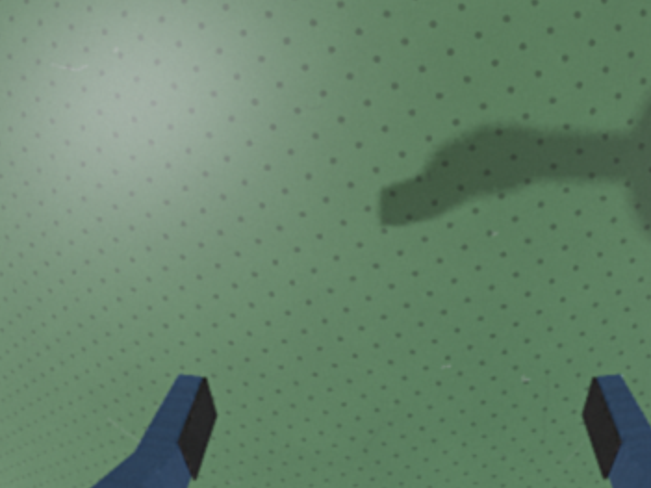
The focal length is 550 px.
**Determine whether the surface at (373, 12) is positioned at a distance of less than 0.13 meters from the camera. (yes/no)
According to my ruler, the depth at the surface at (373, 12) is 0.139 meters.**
no

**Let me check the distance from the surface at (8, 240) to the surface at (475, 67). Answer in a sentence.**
A string stretched from the surface at (8, 240) to the surface at (475, 67) would measure 0.183 meters.

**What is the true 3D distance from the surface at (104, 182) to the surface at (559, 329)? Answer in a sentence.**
Measured point to point, the surface at (104, 182) and the surface at (559, 329) are 0.164 meters apart.

